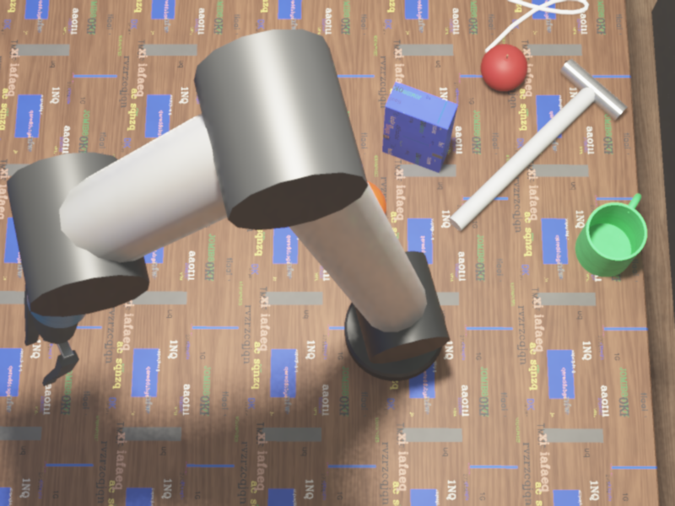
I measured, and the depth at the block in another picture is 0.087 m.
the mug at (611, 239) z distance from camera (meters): 1.8
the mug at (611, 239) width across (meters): 0.1
